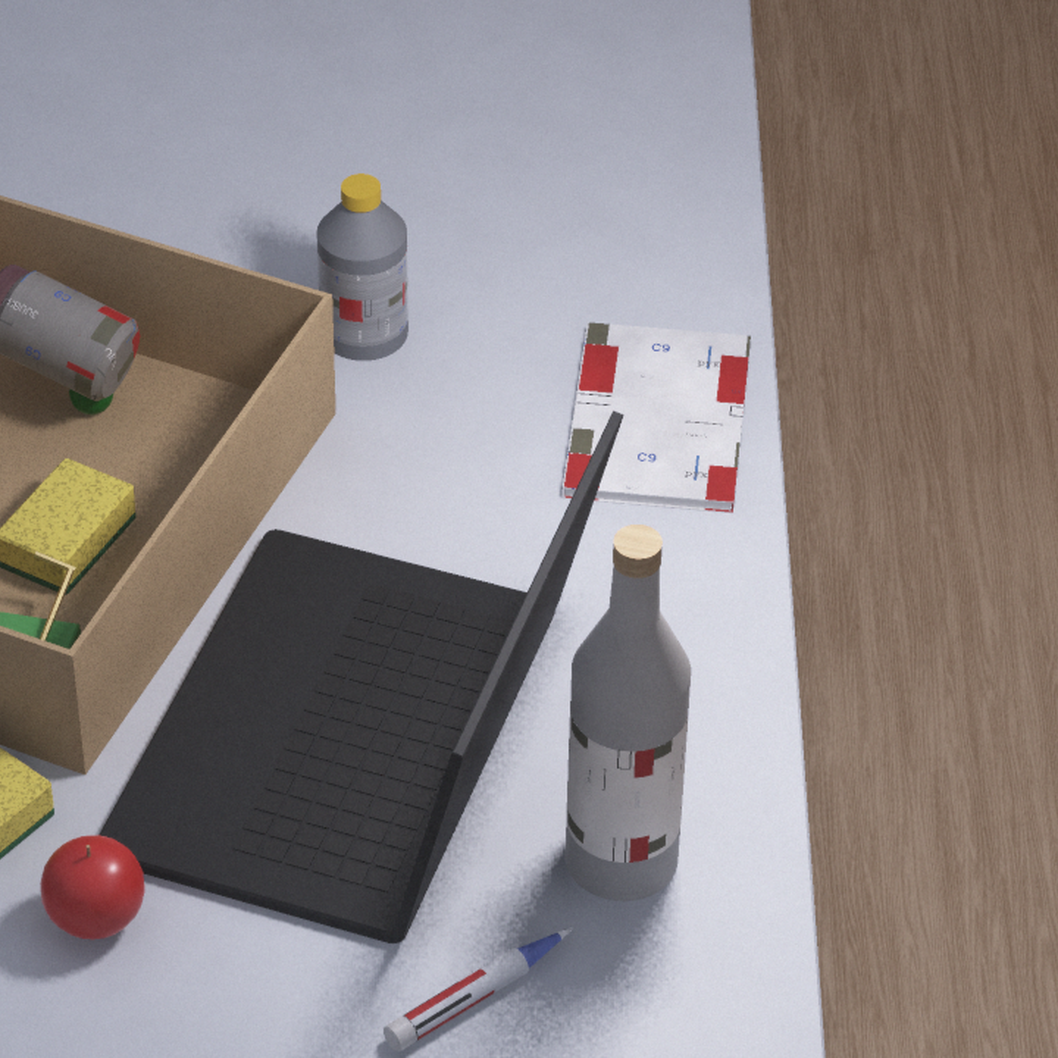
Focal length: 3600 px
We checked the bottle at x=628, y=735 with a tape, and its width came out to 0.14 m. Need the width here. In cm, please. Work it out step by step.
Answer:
Actual span: about 14.0 cm, as given
Answer: 14.0 cm
